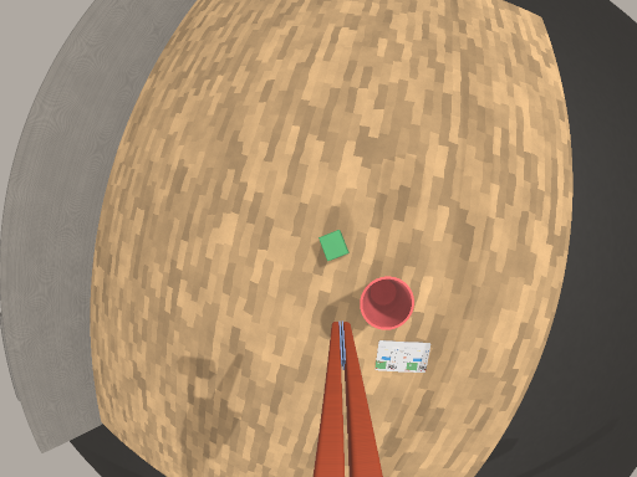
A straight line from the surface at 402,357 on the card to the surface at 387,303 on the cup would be 9.6 cm long.
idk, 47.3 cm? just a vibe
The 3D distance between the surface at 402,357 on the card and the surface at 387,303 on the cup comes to 9.6 cm.
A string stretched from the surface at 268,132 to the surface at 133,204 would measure 37 cm.
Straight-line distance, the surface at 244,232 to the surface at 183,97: 38.5 cm.
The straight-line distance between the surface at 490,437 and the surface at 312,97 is 74.8 cm.
